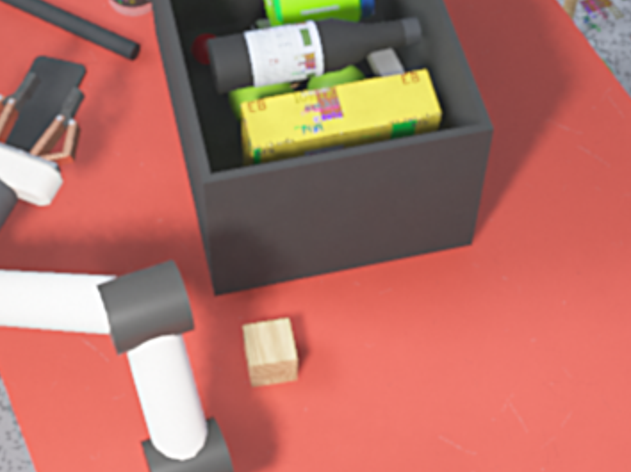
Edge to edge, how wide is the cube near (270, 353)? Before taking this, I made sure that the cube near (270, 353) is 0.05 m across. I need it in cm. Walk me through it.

Real span ≈ 5.0 cm (from the question)
No estimate is needed, so the answer is 5.0 cm.
